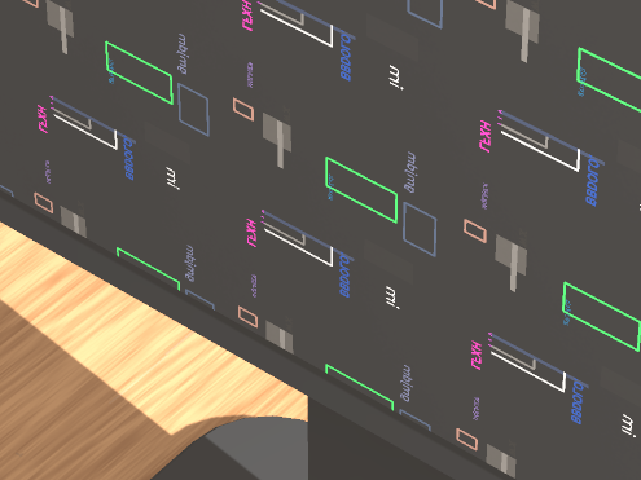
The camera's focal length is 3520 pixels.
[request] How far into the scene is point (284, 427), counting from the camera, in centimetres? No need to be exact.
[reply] 93 cm
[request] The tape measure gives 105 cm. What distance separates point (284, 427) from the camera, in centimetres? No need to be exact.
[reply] 105 cm
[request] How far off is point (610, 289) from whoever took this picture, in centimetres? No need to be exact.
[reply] 77 cm
